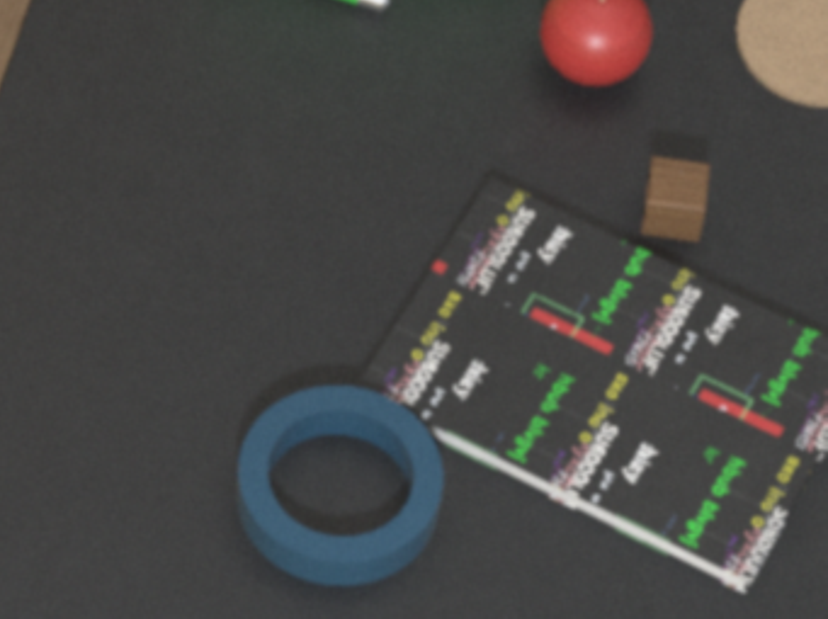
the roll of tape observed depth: 2.5 m
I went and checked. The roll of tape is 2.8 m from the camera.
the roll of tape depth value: 2.8 m
